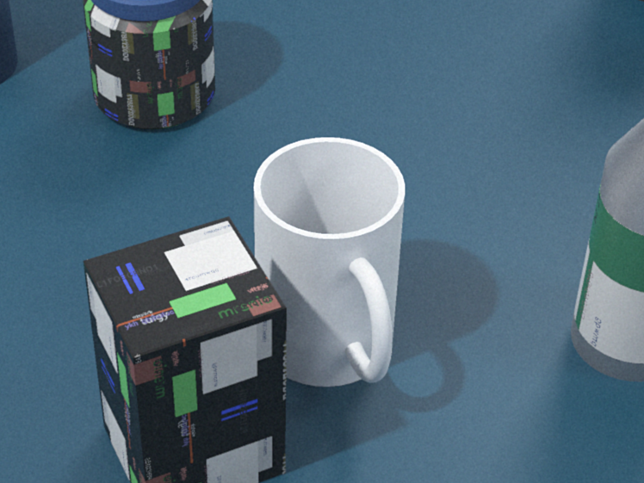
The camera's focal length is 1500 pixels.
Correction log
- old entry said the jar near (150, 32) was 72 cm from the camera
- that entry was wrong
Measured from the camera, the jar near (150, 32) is 90.1 cm away.
